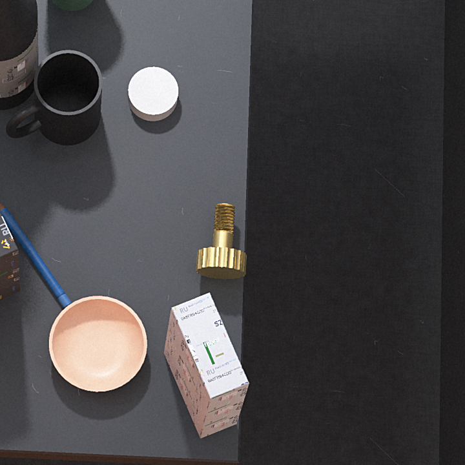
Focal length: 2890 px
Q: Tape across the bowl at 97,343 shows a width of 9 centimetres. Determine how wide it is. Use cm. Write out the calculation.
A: Physical size = 9.0 cm, as given
There's nothing to calculate: the width is 9.0 cm.
